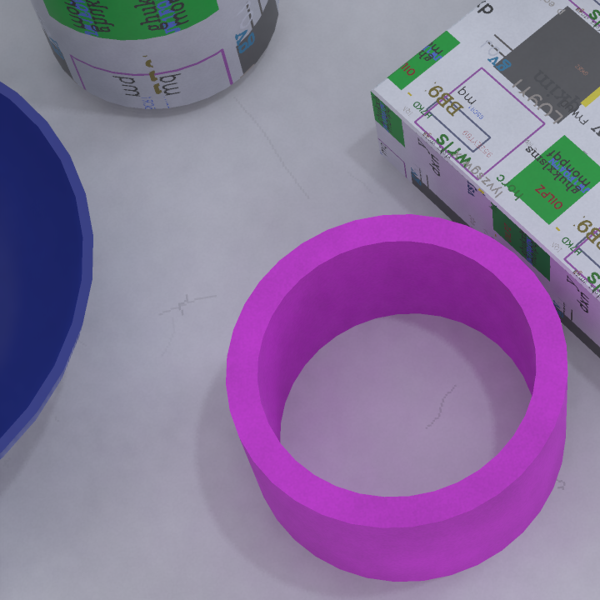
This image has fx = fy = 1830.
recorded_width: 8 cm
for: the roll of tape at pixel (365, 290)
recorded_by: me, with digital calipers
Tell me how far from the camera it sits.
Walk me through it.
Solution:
Actual size ≈ 8.0 cm, as given
Endpoints: (227, 397), (566, 397)
Size in the image = 566 - 227 = 339 px
Depth = focal length · actual size / size in the image = 1830 · 8.0 / 339 = 43.2 cm
